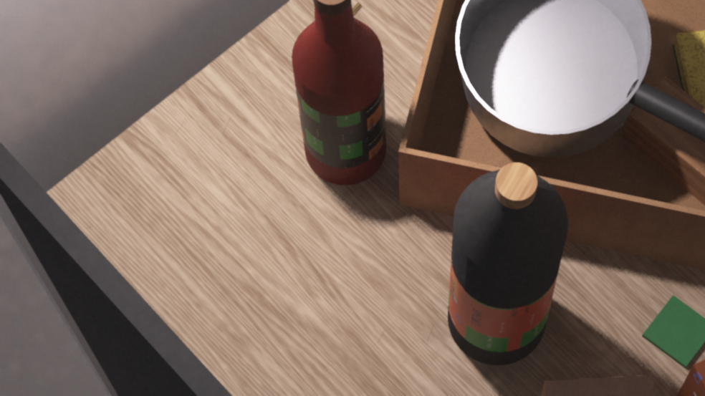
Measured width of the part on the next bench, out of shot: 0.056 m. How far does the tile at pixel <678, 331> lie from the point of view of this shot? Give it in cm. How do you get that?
Real span ≈ 4.6 cm
Endpoints: (657, 315), (700, 347)
Apparent span = sqrt((700 - 657)^2 + (347 - 315)^2) = 54 px
Focal length ≈ 1660 px
Distance from the camera = focal length * real span / apparent span = 1660 * 4.6 / 54 = 141.4 cm
